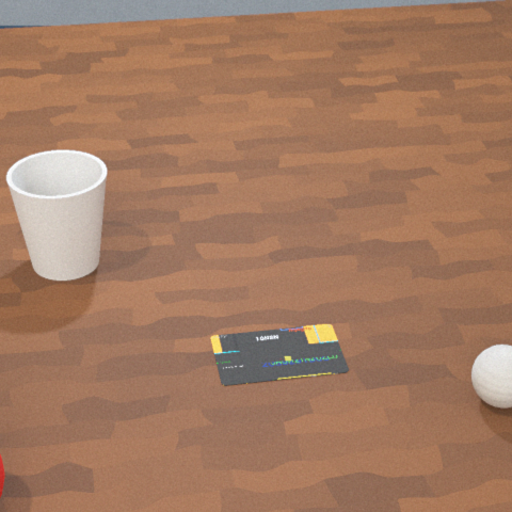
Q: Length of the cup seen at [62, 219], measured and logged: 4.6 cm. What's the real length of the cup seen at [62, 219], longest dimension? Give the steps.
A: True size ~ 4.6 cm (your figure)
Answer: 4.6 cm
